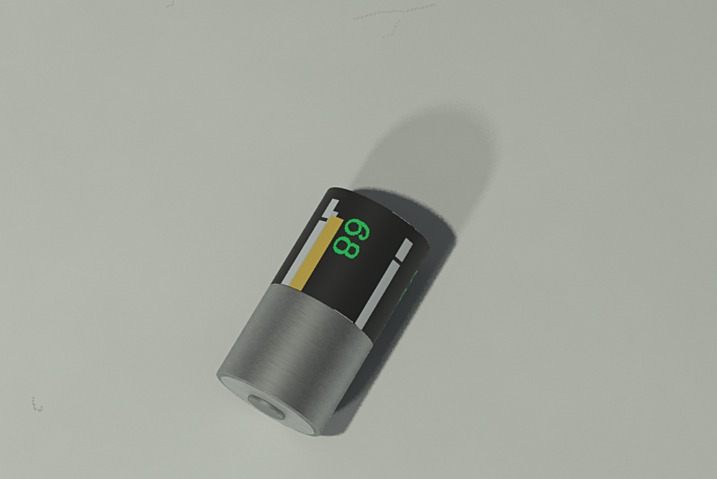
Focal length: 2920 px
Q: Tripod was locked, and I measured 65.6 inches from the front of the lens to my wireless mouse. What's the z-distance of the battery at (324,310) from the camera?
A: approx. 30.9 inches
